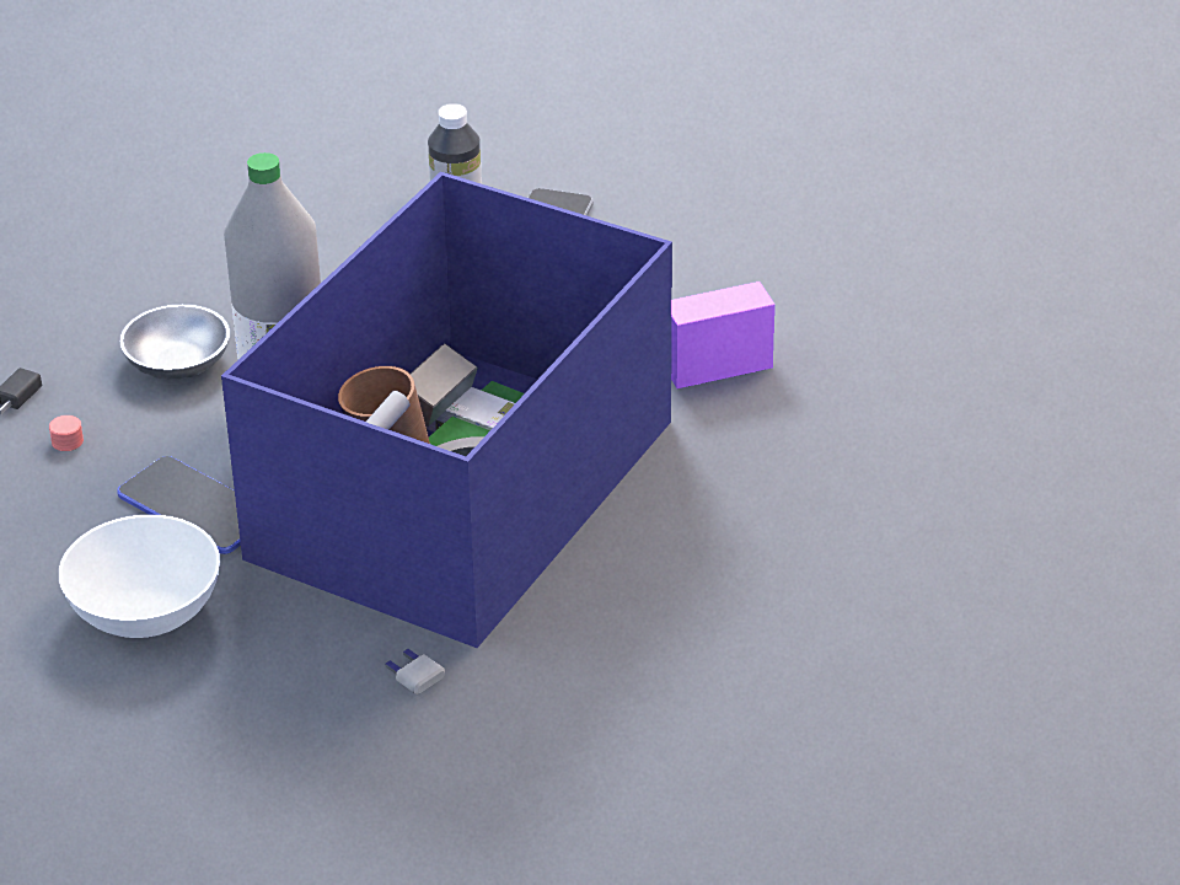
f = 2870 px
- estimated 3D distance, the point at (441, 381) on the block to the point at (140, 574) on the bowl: 36 cm.
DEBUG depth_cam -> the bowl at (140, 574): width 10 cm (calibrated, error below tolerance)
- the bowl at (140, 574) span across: 10 cm.
